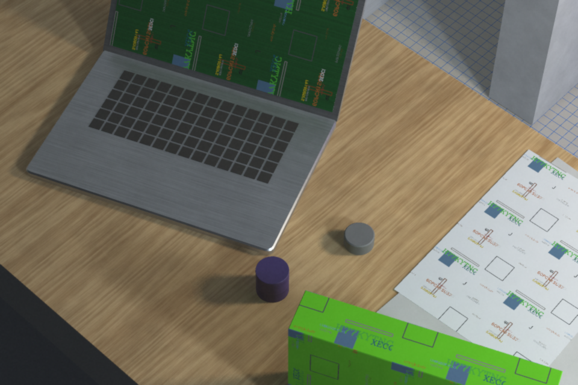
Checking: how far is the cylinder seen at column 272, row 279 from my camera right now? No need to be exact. I'd say 1.7 m.
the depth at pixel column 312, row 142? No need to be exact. About 1.9 m from the camera.
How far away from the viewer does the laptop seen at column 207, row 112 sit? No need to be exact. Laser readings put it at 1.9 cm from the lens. 1.9 cm can't be right. It looks like about 1.9 m.
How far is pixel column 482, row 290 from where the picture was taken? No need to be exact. Pixel column 482, row 290 sits about 1.8 m away.
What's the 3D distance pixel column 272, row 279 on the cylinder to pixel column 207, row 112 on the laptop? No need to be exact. The distance is about 0.3 m.
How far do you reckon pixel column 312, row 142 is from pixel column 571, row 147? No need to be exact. Estimated: 1 m.
